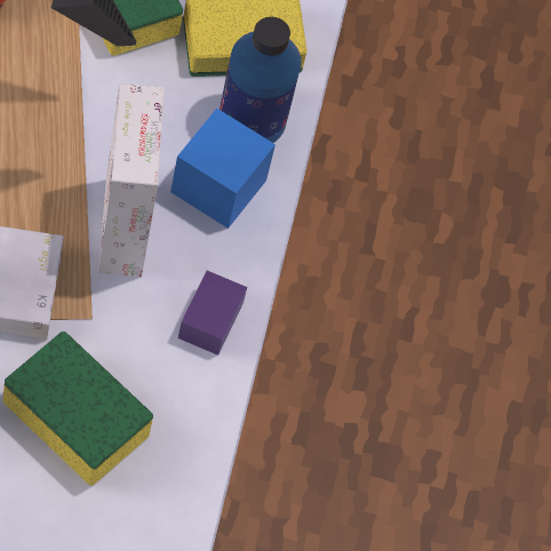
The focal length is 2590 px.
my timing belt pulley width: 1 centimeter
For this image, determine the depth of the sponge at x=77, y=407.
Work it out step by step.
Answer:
Physical size ≈ 7.5 cm
Edges: (45, 441), (109, 374)
Size in the image = √((109 - 45)² + (441 - 374)²) = 93 px
Distance = focal length × physical size / size in the image = 2590 × 7.5 / 93 = 208.9 cm
